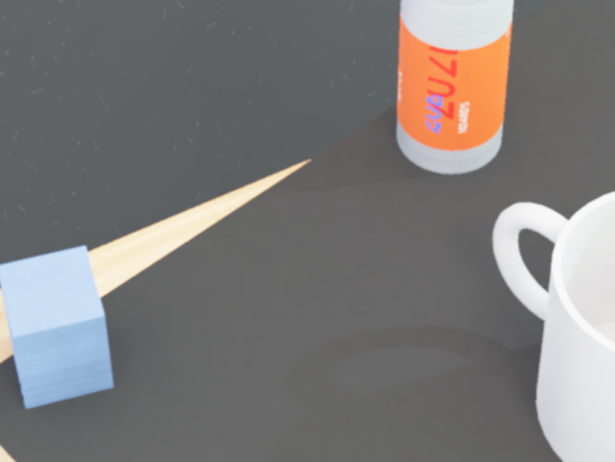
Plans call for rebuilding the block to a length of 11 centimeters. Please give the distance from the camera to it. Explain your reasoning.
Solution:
Actual size ≈ 5.8 cm
Endpoints: (41, 255), (72, 396)
Size in the image = √((72 - 41)² + (396 - 255)²) = 144 px
Focal length ≈ 1860 px
Depth = focal length · actual size / size in the image = 1860 · 5.8 / 144 = 74.9 cm
